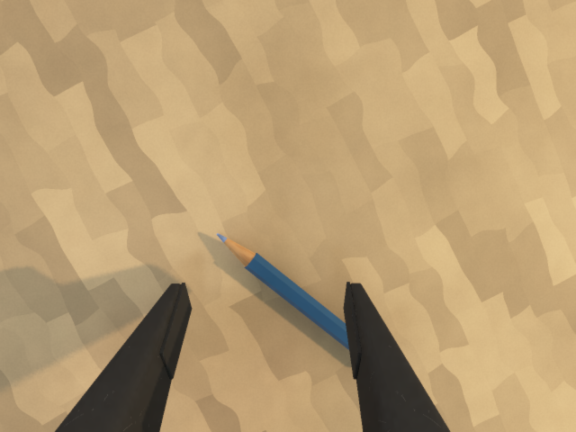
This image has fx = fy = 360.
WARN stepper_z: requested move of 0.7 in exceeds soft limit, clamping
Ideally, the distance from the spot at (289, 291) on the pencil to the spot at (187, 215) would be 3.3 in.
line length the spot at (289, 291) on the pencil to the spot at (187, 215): 2.3 in
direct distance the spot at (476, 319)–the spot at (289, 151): 4.9 in
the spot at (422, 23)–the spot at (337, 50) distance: 1.7 in
